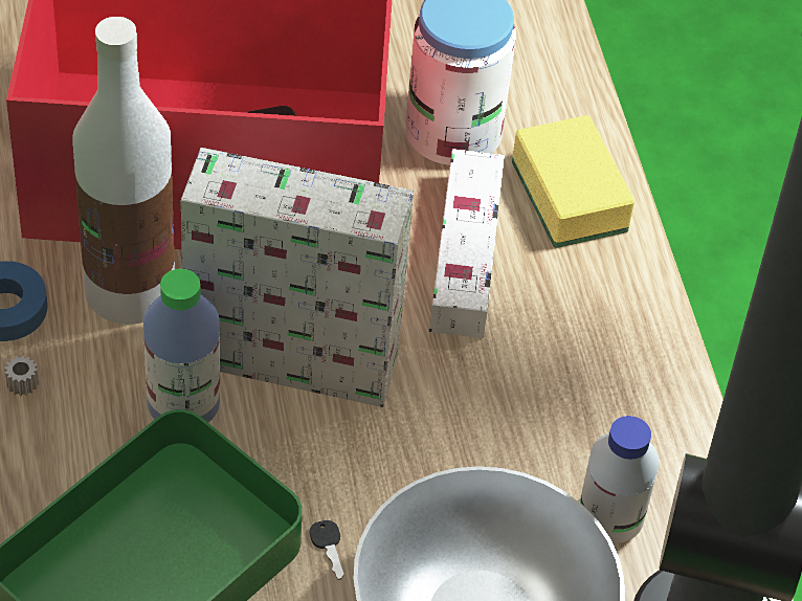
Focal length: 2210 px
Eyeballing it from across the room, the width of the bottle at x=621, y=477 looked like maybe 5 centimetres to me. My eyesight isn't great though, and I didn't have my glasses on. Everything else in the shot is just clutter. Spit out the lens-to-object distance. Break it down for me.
True size ≈ 5.0 cm
Edges: (587, 470), (653, 487)
Size in pixels = sqrt((653 - 587)^2 + (487 - 470)^2) = 68 px
Distance = focal length * true size / size in pixels = 2210 * 5.0 / 68 = 162.5 cm
